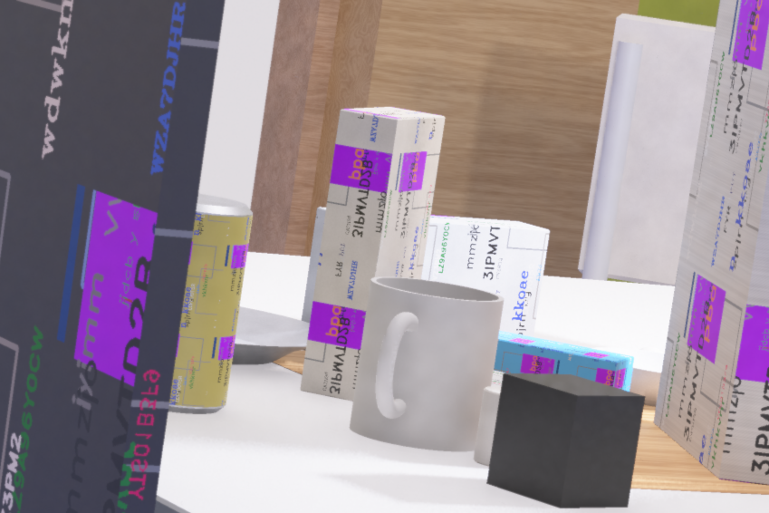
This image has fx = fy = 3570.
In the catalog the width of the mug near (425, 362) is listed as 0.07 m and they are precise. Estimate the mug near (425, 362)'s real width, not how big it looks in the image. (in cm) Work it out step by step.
Real size ≈ 7.0 cm (from the question)
There's nothing to calculate: the width is 7.0 cm.
